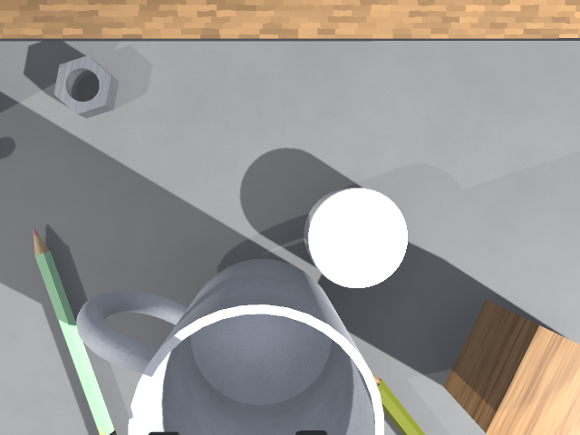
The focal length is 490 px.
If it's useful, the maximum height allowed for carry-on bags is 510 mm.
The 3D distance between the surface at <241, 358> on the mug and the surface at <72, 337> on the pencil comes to 88 mm.
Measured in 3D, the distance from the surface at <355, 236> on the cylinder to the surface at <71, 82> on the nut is 164 mm.
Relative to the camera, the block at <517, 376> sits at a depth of 219 mm.
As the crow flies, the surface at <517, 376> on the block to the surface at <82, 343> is 214 mm.
